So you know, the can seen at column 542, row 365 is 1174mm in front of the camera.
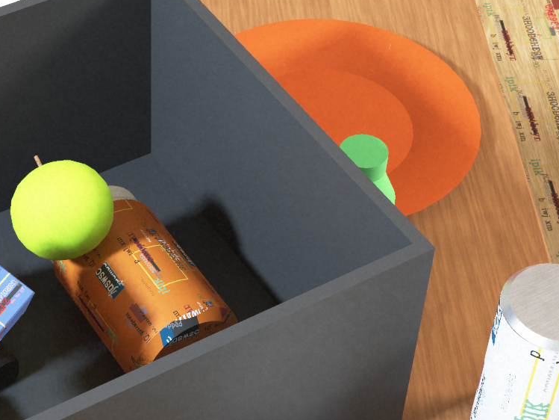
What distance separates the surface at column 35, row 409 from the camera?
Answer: Seen from the camera, the surface at column 35, row 409 lies at a depth of 1283mm.
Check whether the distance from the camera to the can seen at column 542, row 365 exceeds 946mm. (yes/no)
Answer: yes
